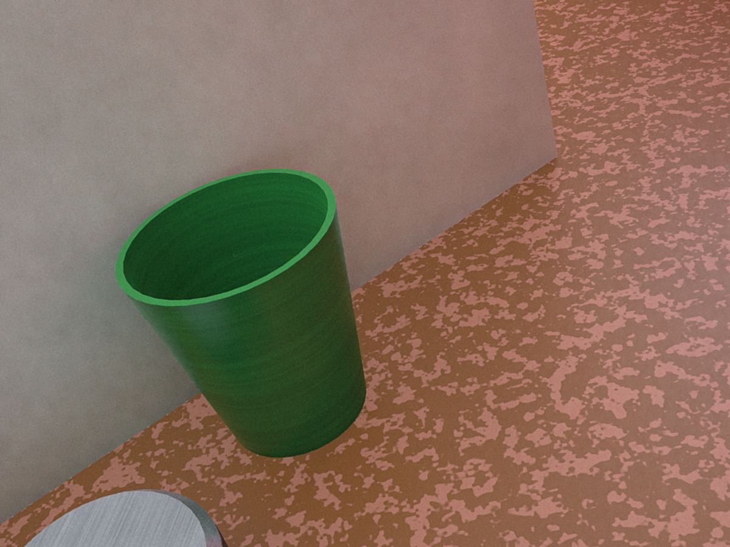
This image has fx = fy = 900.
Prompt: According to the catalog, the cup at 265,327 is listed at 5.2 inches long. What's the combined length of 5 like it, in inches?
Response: 26

